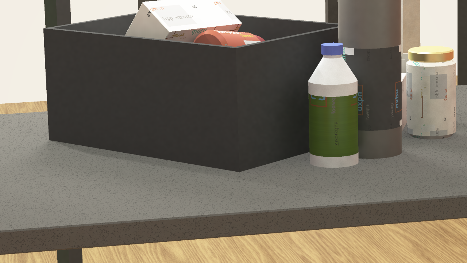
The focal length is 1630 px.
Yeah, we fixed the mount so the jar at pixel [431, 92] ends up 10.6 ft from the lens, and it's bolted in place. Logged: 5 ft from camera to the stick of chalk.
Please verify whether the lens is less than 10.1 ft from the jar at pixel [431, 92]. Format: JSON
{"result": false}

